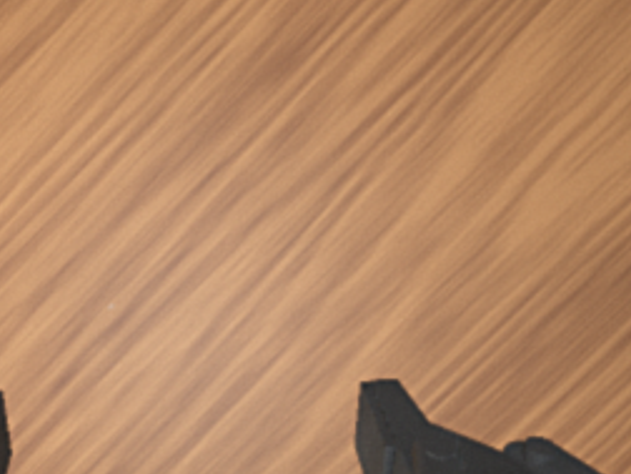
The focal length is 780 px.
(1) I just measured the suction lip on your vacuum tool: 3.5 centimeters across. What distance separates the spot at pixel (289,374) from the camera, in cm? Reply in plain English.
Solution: It's about 21.7 centimeters away.
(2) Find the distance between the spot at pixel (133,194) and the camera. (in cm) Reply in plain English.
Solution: Close to 21.4 centimeters.
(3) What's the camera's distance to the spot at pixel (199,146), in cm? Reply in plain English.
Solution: 21.6 centimeters or so.
